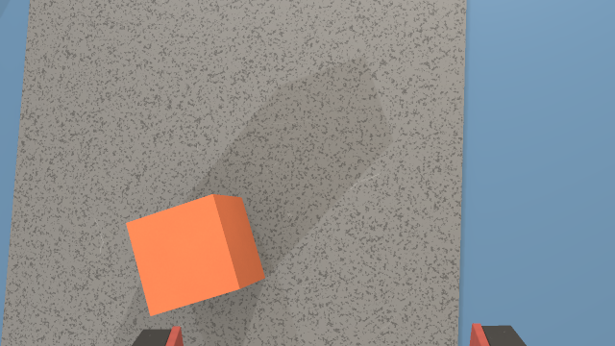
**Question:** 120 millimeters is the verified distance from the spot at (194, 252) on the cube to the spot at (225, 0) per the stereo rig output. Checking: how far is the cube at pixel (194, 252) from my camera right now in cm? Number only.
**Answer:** 20.8

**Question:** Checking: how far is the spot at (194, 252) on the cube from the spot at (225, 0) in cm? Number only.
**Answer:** 12

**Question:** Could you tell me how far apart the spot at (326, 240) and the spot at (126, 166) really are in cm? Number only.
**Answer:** 10.1

